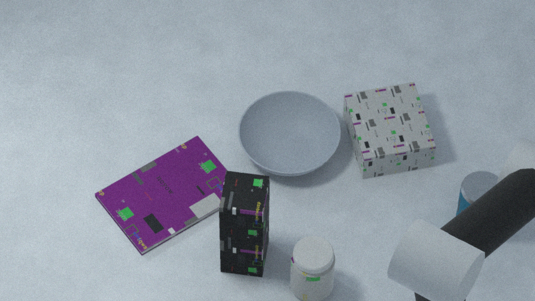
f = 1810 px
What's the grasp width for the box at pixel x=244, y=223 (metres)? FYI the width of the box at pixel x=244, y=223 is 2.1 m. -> About 0.08 m, going by the photo. Is 2.1 m a typo?
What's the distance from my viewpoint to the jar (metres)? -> 2.93 m
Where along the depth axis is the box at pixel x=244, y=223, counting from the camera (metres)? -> 2.91 m
